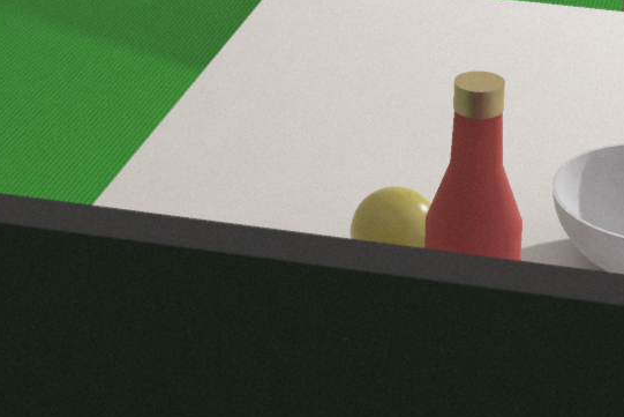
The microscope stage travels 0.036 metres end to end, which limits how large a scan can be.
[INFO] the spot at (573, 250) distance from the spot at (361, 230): 0.18 metres
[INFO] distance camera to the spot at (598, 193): 1.3 metres
